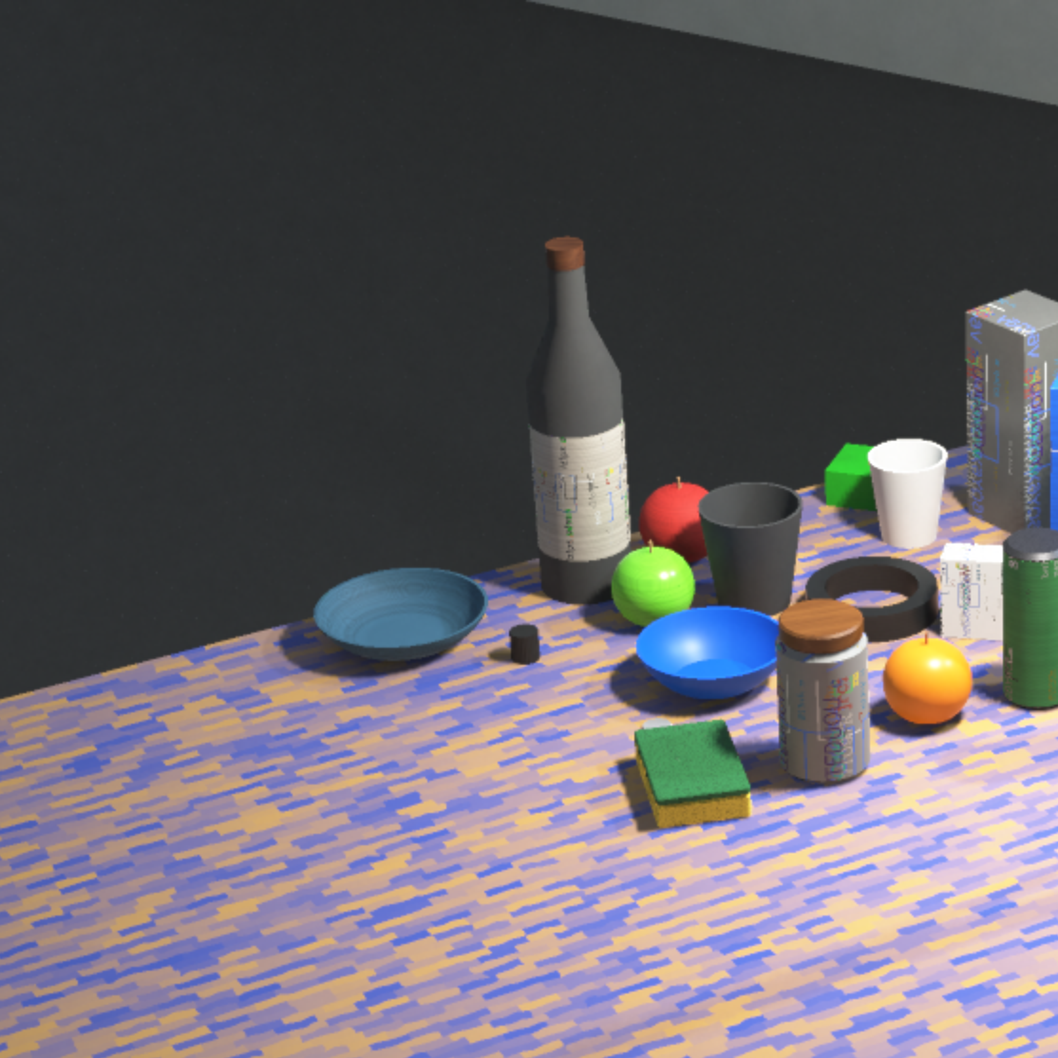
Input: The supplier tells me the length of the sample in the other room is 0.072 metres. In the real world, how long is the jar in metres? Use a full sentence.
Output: The overall length of the jar works out to 0.14 metres.
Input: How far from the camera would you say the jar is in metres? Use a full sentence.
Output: The jar has a depth from the camera of 2.58 metres.
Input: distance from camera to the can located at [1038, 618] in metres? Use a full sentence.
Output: The camera is separated from the can located at [1038, 618] by 2.67 metres.
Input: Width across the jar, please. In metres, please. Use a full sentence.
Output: The width of the jar is 0.07 metres.
